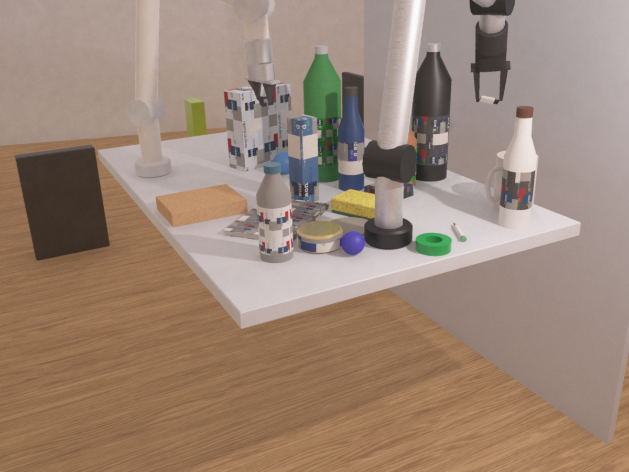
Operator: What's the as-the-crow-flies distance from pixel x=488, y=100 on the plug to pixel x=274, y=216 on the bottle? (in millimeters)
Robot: The distance is about 737mm.
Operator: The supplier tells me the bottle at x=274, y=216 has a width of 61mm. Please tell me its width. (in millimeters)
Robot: 61mm wide.
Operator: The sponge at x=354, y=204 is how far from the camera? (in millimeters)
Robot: The depth is 1403mm.
